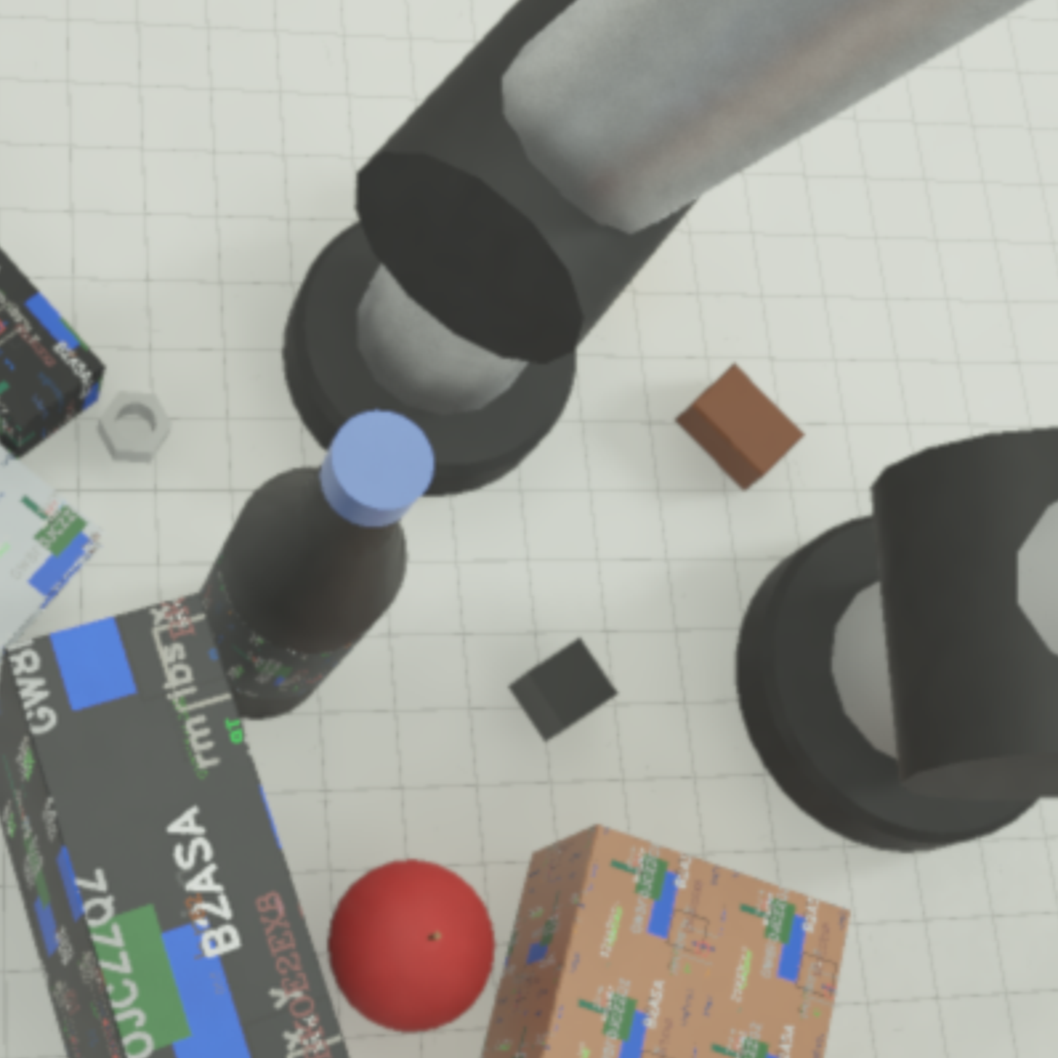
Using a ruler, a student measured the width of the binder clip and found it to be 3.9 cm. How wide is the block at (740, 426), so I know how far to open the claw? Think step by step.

Depth ≈ 80.7 cm
Opposite edges: (706, 392), (774, 463)
Span in pixels = √((774 − 706)² + (463 − 392)²) = 98 px
Focal length ≈ 1870 px
Actual span = depth × span in pixels ÷ focal length = 80.7 × 98 ÷ 1870 = 4.2 cm
